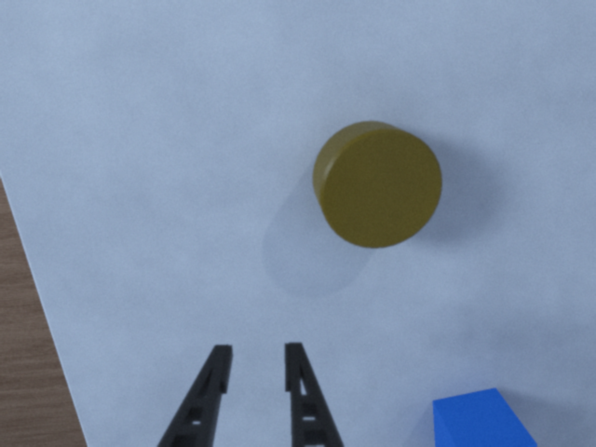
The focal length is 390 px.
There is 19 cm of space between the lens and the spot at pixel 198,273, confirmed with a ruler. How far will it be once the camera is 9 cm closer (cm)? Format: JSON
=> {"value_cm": 10}
